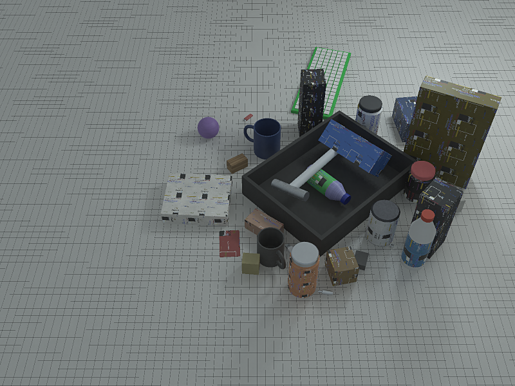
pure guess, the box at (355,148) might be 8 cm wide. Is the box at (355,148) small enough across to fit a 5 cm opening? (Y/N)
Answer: N
